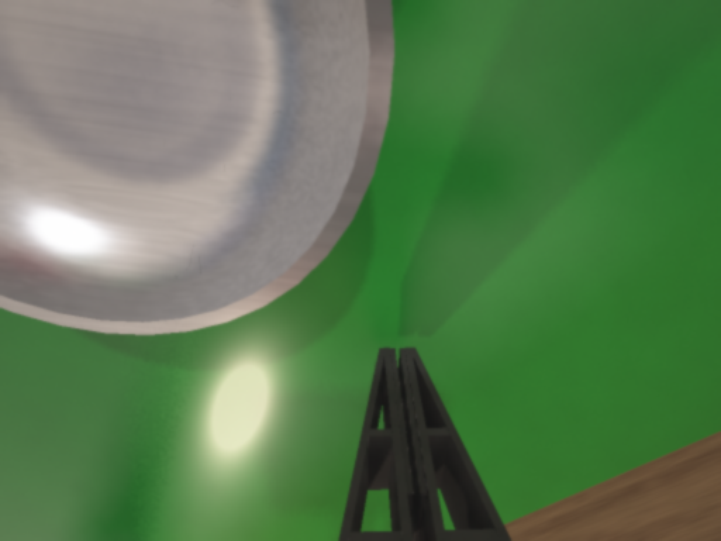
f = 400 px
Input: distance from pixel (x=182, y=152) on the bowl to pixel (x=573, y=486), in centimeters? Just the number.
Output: 16.8
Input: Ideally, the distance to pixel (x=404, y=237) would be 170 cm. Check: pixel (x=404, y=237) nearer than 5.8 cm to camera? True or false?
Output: False.
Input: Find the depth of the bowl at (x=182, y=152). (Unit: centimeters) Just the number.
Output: 7.5
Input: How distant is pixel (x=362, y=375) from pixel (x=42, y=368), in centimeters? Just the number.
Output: 9.1
